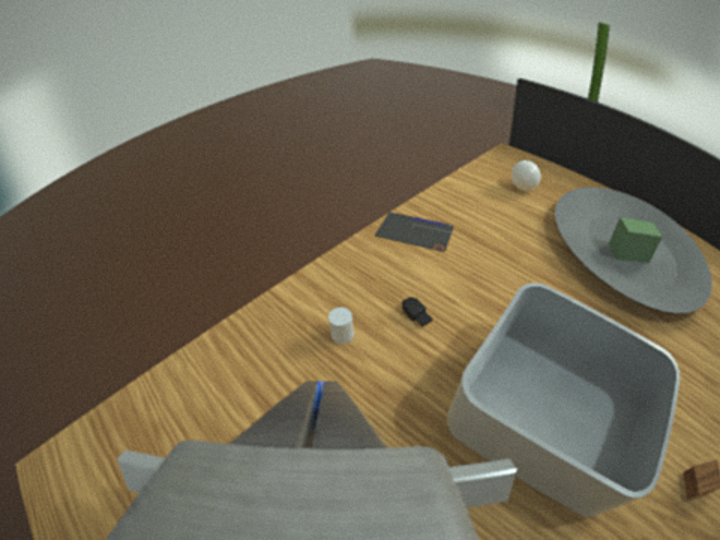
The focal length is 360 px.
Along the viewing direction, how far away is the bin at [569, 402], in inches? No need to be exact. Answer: about 10 inches
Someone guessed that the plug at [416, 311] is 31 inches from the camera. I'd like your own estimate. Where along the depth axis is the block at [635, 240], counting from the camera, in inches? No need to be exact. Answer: about 13 inches
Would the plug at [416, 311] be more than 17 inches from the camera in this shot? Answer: no
